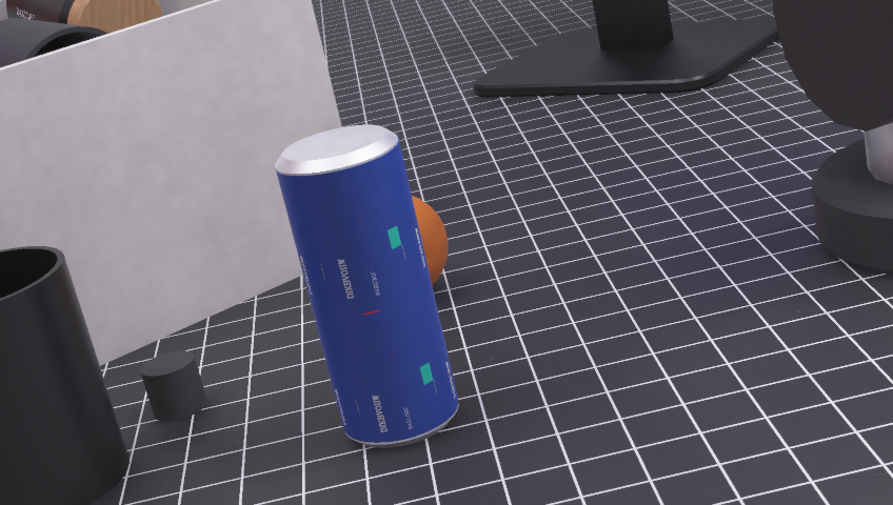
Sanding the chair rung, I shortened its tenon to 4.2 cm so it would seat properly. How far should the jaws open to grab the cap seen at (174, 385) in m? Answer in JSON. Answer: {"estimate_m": 0.026}
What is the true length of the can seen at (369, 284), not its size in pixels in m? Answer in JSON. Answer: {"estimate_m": 0.139}
